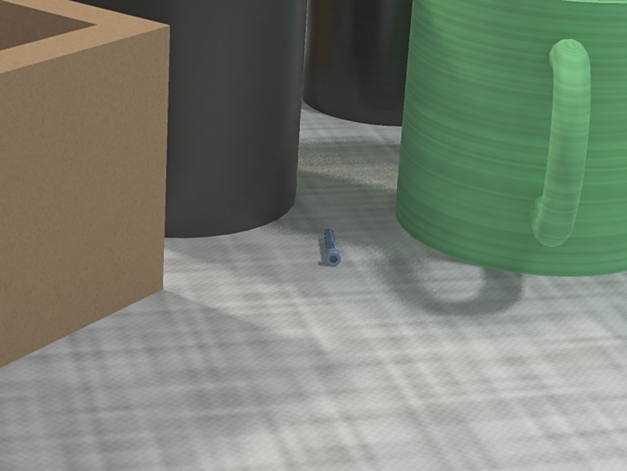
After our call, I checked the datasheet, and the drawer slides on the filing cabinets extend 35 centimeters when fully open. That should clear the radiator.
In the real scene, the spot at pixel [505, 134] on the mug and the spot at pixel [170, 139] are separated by 10 centimeters, point to point.
